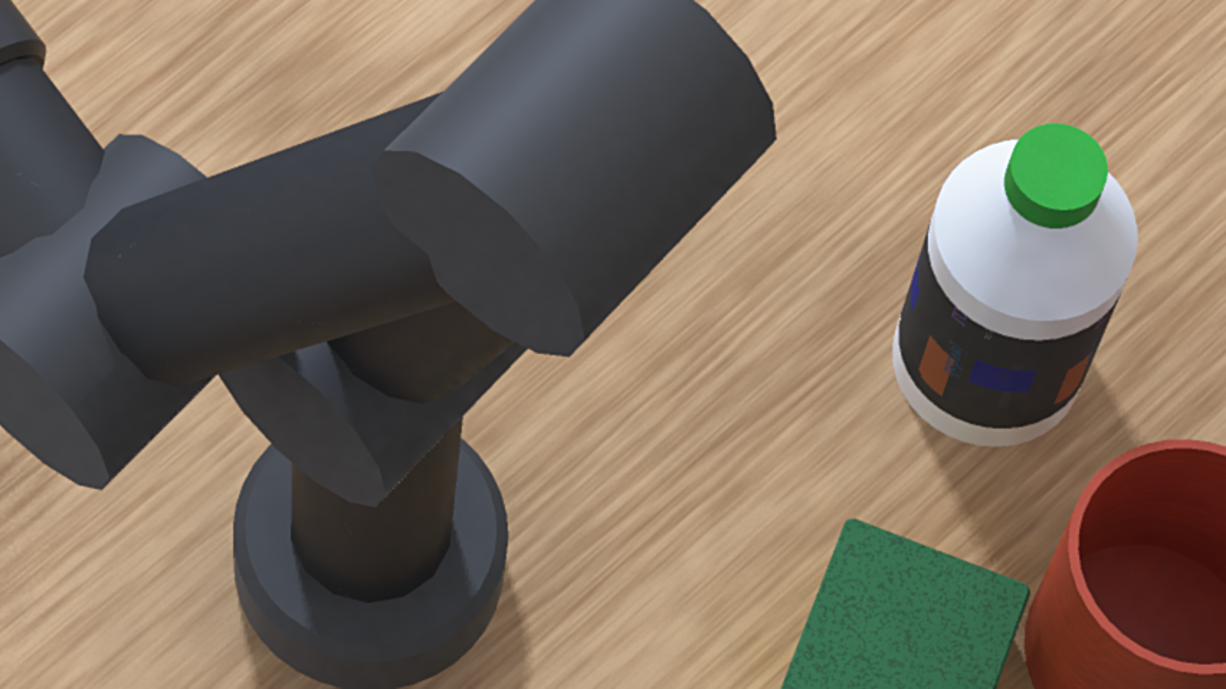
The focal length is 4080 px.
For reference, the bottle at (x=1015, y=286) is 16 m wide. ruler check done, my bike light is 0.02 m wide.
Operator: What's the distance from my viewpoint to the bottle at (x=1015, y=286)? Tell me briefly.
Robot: That's 1.27 m.
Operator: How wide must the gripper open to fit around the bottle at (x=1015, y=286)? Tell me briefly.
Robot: It looks closer to 0.06 m, so I'd double-check that 16 m.
